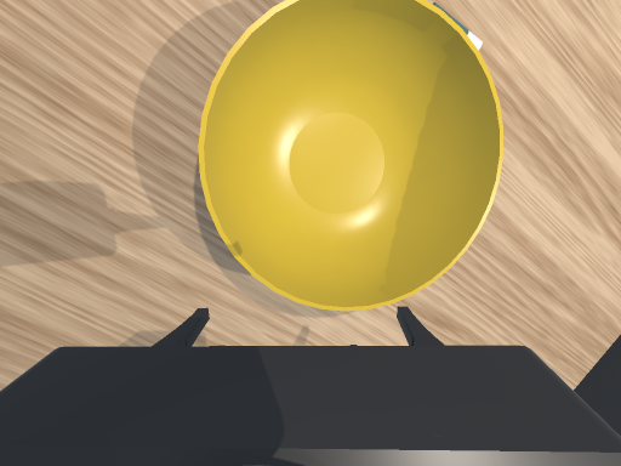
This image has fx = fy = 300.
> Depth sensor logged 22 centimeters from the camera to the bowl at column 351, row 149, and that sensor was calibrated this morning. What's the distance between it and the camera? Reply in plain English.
It's 22 centimeters.
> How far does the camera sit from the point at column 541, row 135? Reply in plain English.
Depth: 25 centimeters.
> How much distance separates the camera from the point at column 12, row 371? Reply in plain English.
21.4 centimeters.
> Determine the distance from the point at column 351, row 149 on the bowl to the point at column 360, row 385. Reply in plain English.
18.9 centimeters
